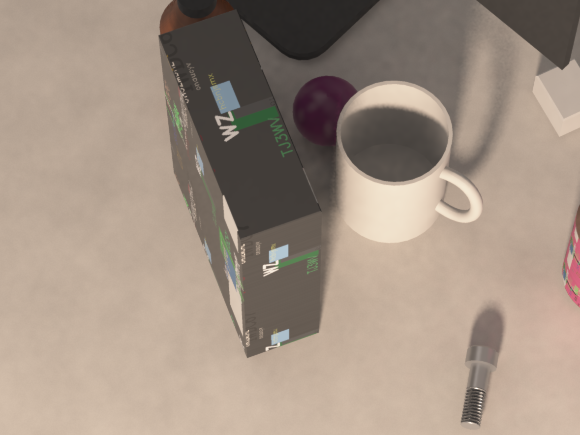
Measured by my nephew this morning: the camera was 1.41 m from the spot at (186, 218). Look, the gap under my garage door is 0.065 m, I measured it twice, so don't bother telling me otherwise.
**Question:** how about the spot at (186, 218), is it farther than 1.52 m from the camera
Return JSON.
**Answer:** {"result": false}

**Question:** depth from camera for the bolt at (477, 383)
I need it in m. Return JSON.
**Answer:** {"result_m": 1.35}

